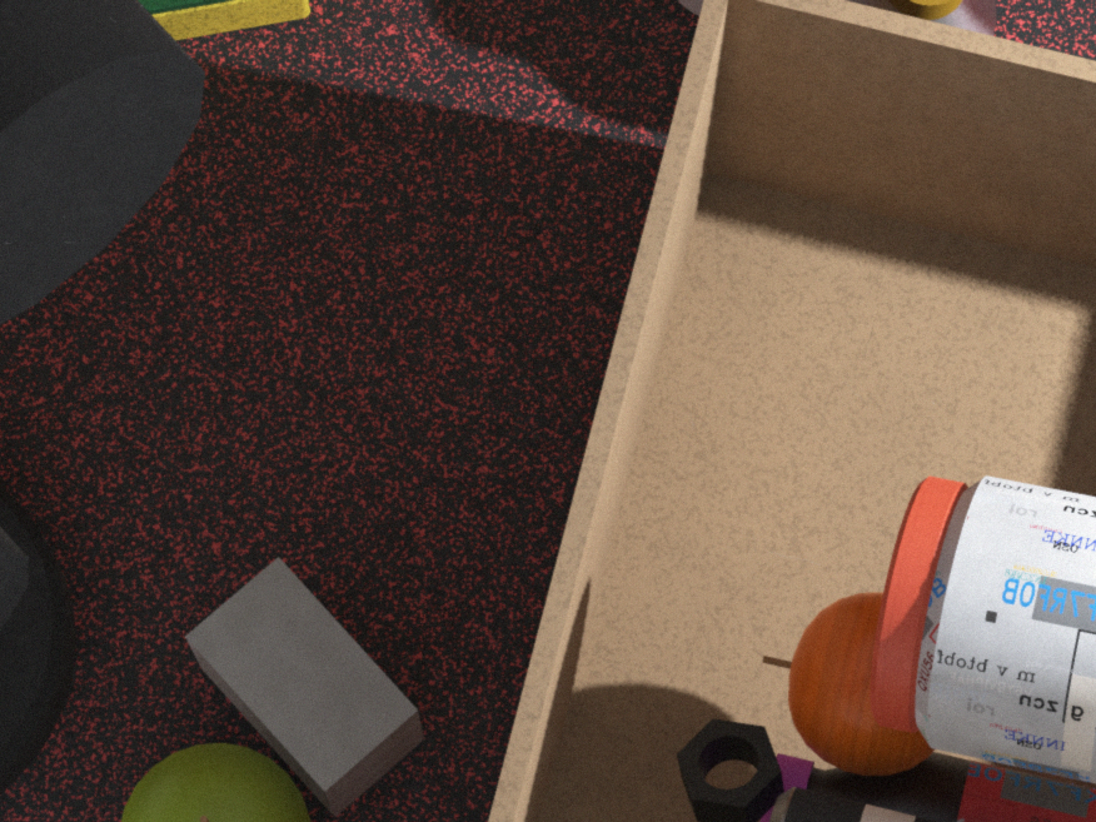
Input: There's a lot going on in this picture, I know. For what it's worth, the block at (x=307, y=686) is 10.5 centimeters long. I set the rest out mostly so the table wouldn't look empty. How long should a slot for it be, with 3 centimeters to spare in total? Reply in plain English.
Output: Going by the figure you gave, it's 13.5 centimeters.
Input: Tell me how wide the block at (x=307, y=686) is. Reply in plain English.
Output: The physical width of the block at (x=307, y=686) comes out to 5.7 centimeters.
